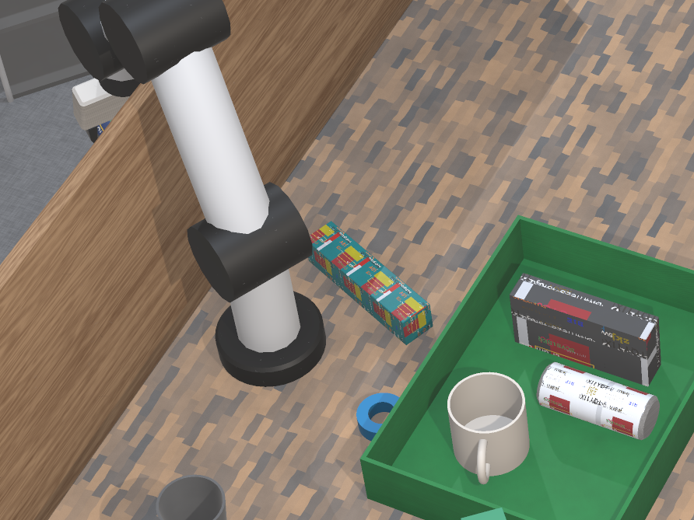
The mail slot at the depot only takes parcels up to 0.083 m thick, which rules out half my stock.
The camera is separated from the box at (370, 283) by 3.1 m.
